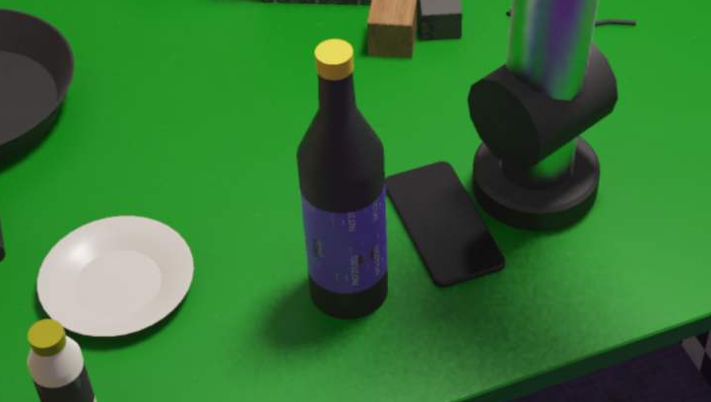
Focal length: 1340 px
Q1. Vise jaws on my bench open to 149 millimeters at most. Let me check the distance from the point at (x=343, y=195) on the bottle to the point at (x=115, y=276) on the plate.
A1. 291 millimeters

